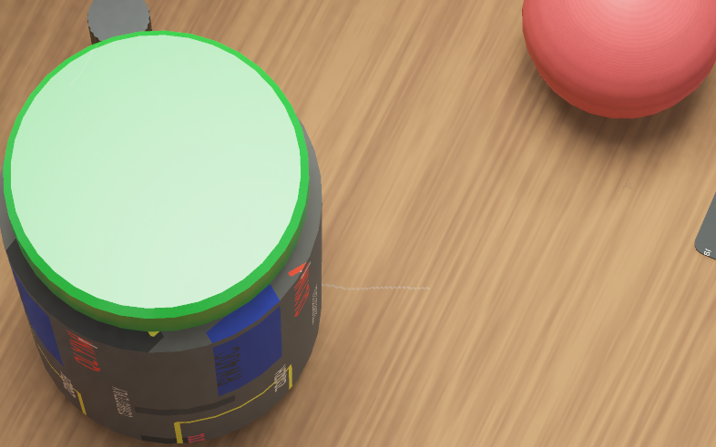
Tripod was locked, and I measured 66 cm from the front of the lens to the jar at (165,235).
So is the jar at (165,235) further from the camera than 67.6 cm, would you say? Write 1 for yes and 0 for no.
0
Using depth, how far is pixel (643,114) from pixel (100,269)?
About 17.3 cm
